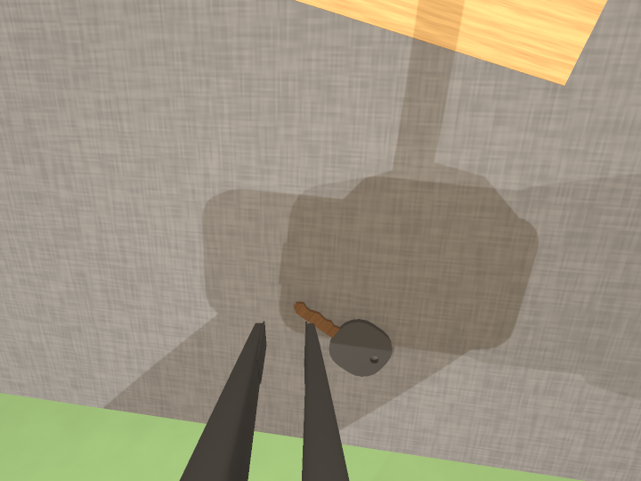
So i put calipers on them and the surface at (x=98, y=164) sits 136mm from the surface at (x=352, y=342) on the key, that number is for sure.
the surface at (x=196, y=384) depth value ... 187mm
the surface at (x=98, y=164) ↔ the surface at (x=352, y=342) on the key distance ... 136mm
